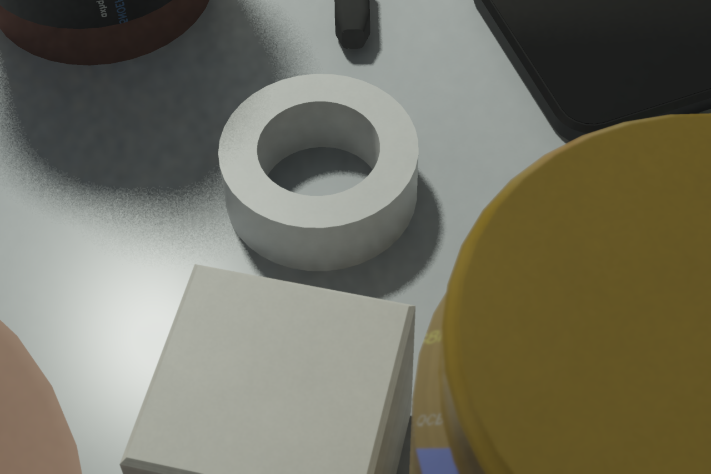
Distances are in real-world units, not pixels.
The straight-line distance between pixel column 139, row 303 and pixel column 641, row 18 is 6.6 inches.
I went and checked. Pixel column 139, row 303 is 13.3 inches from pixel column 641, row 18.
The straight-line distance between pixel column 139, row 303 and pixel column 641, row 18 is 13.3 inches.
